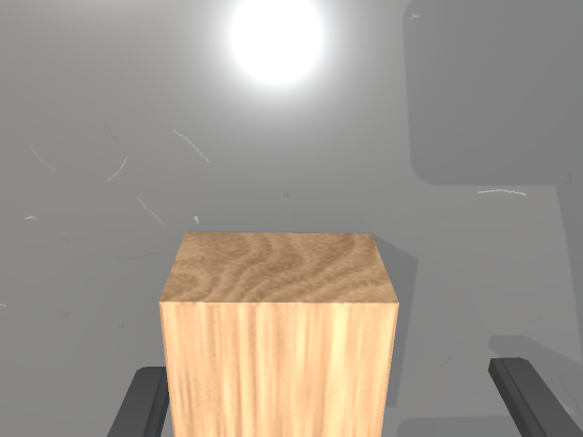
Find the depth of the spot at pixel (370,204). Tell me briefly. 0.117 m.
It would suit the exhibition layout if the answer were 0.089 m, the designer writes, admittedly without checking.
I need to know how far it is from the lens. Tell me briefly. Around 0.117 m.
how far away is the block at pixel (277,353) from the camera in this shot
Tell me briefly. 0.095 m or so.
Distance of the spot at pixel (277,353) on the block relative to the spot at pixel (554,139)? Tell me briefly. It's about 0.077 m.
